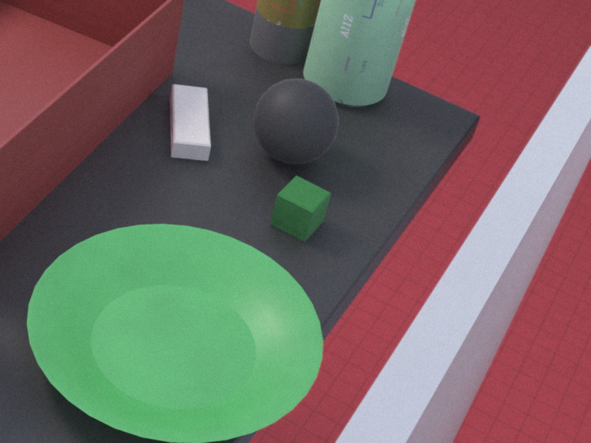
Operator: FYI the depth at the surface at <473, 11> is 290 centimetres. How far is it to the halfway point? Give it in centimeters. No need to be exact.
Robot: That comes to 145 centimetres.
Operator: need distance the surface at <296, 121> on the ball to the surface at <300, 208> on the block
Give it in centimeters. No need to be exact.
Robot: 8 centimetres
